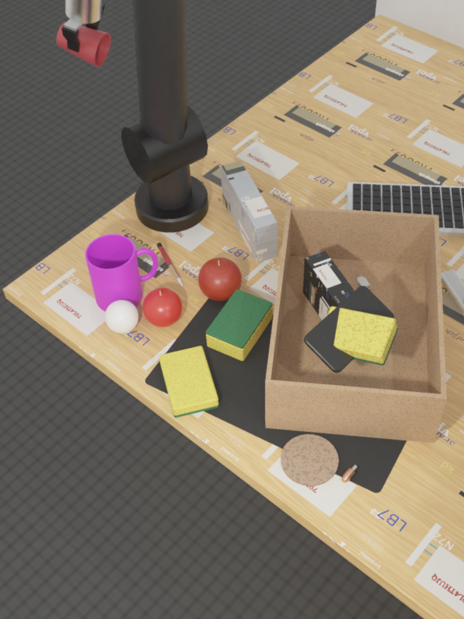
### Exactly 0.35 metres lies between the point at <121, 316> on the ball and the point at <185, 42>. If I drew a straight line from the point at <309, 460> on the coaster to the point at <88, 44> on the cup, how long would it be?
around 0.69 metres

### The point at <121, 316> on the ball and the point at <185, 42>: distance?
0.35 metres

